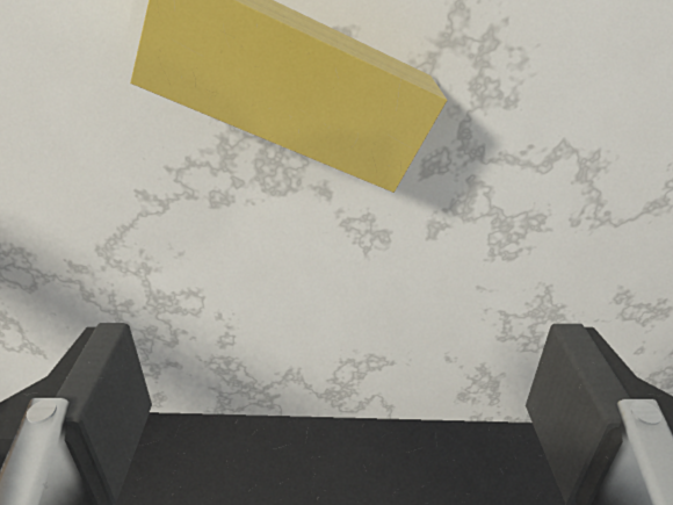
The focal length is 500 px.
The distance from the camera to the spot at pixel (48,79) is 26 centimeters.
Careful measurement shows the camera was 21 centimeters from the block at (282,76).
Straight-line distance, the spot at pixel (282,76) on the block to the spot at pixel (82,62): 11 centimeters.
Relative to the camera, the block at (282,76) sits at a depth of 21 centimeters.
